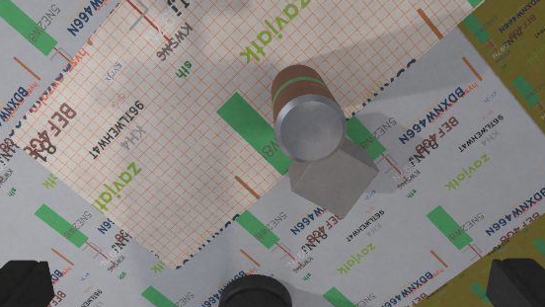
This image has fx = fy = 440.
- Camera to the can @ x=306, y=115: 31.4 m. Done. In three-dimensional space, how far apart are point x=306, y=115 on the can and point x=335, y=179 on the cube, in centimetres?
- My estimate is 11.7 centimetres.
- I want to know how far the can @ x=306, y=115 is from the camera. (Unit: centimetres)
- About 31.4 centimetres, going by the photo. Is 31.4 m a typo?
